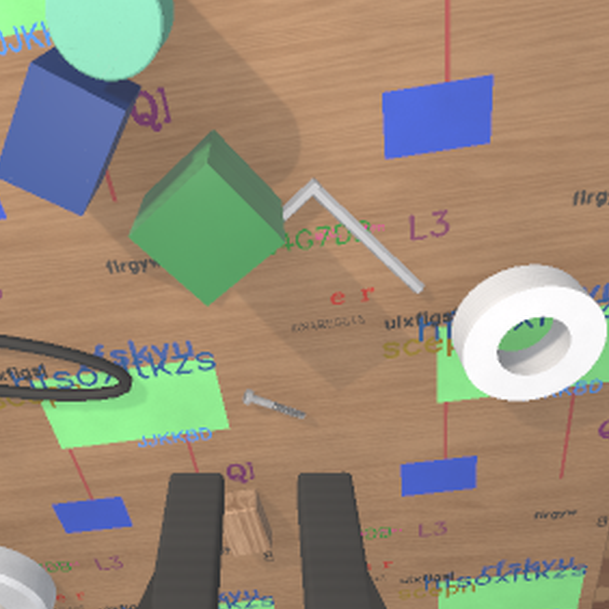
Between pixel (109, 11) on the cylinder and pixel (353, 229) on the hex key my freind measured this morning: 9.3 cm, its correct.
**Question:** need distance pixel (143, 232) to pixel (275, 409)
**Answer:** about 9.7 cm

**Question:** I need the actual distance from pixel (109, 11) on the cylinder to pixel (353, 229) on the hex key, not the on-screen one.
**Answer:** 9.3 cm

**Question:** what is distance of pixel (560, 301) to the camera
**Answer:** about 20.3 cm

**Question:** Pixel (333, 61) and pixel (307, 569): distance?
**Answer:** about 14.4 cm

